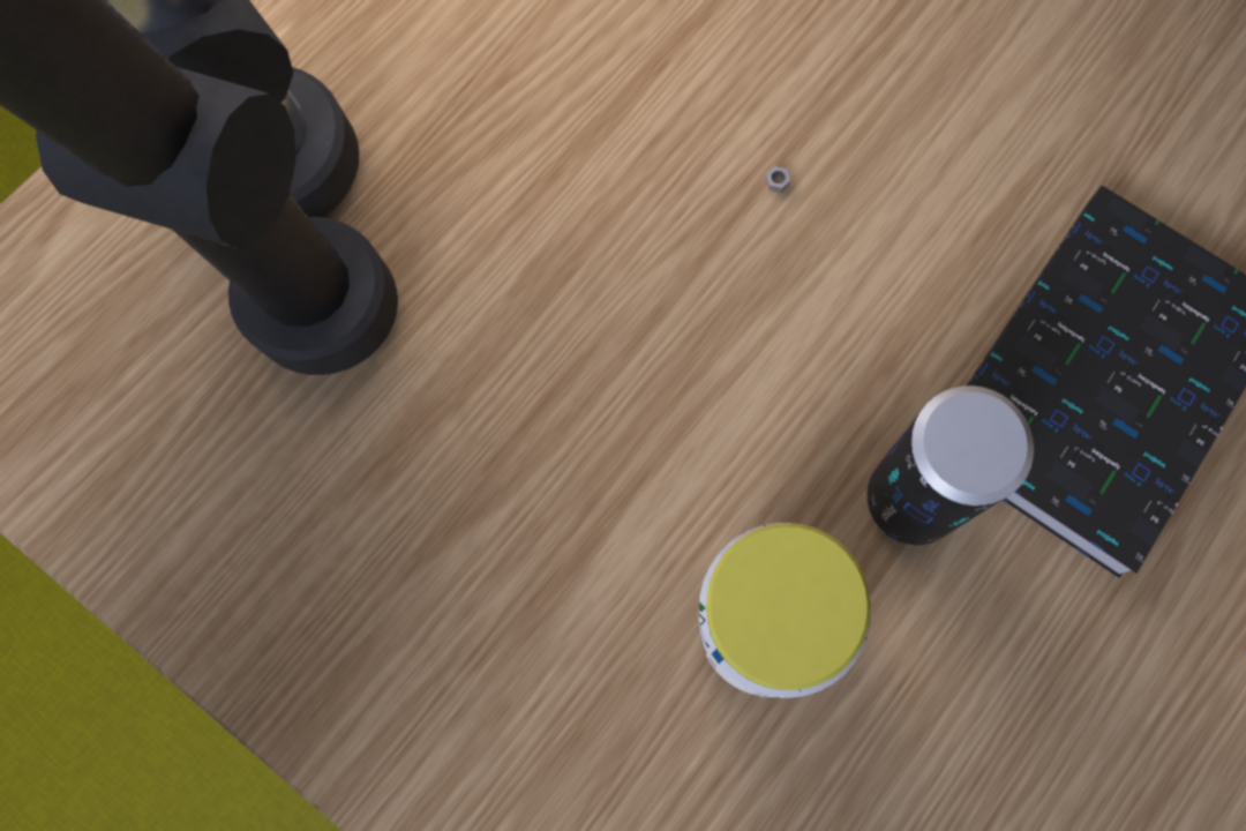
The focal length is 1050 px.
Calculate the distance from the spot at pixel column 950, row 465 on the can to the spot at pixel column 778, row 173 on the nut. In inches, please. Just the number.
9.9

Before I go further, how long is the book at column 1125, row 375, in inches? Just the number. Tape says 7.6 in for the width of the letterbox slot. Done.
7.4

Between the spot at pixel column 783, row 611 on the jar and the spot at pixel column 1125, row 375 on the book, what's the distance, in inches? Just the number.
10.1

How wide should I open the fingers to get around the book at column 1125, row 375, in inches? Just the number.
5

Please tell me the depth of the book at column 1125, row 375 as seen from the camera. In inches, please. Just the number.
22.7

